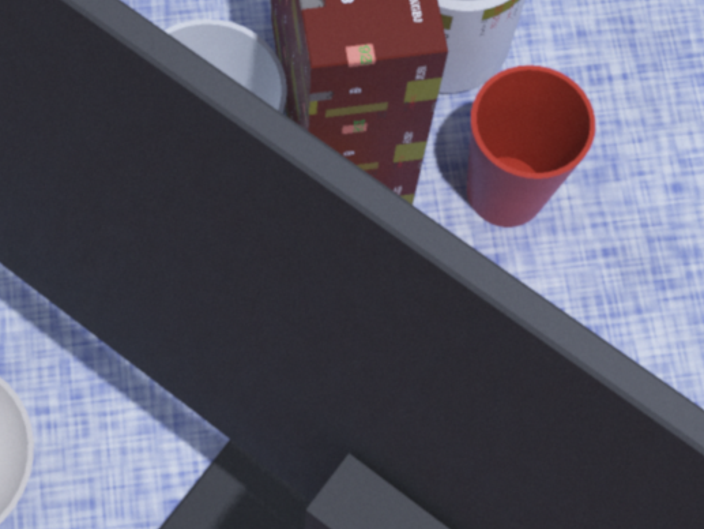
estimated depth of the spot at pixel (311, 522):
0.49m
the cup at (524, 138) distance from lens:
0.804m
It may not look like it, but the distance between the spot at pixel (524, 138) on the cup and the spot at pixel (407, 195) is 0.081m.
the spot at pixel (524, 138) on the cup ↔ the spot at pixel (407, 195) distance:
0.081m
